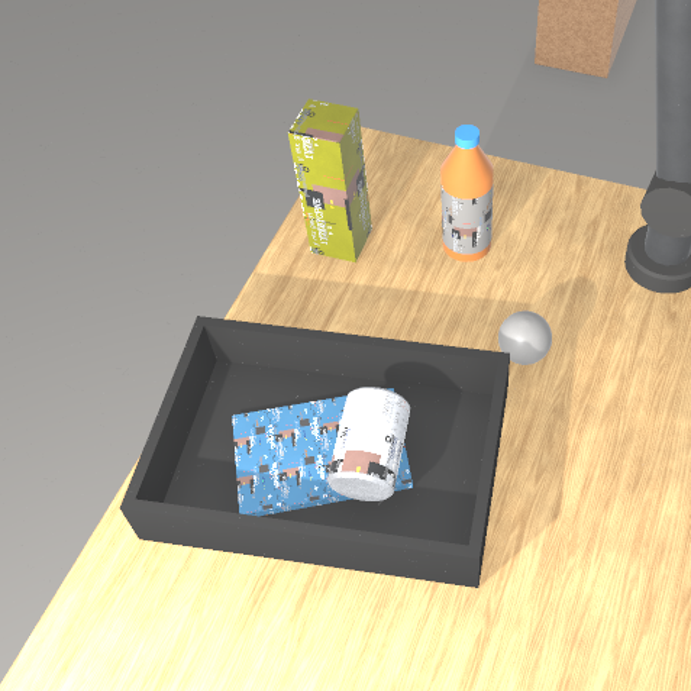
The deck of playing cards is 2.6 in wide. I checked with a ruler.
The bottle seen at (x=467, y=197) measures 2.5 in across.
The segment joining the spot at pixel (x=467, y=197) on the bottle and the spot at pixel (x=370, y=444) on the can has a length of 14.1 in.
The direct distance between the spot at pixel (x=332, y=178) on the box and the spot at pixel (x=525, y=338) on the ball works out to 12.2 in.
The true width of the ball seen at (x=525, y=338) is 2.5 in.
